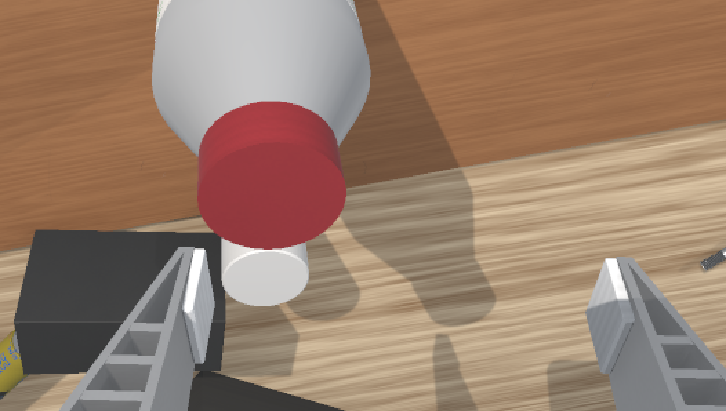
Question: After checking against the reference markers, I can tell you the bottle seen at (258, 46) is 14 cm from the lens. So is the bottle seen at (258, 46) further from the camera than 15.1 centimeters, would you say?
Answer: no

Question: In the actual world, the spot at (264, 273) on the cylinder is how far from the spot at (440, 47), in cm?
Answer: It comes to 9.9 centimeters.

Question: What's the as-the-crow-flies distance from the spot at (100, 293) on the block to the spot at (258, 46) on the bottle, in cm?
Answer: Straight line: 16.3 centimeters.

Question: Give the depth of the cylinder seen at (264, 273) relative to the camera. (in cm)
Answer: That's 26.8 centimeters.

